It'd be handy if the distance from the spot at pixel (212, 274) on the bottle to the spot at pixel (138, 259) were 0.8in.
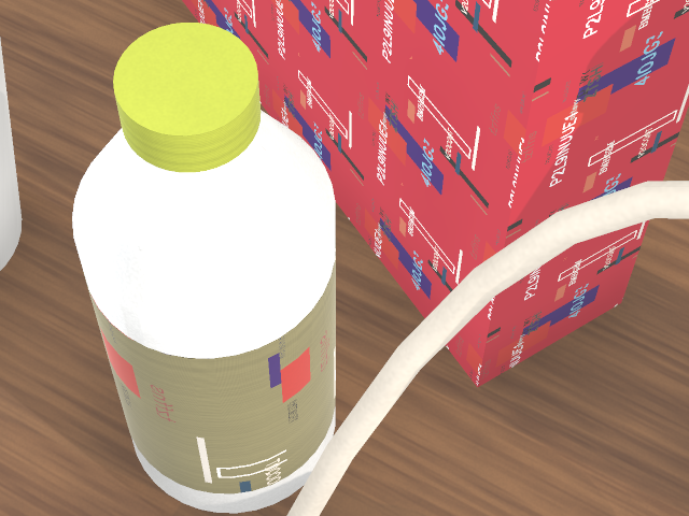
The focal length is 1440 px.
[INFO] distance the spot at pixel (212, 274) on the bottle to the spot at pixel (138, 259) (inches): 0.7
